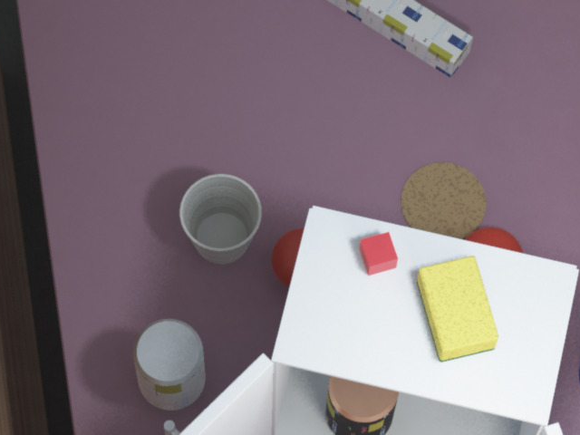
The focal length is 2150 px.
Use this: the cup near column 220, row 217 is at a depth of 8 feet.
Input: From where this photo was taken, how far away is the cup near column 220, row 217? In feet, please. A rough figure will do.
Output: 8 feet
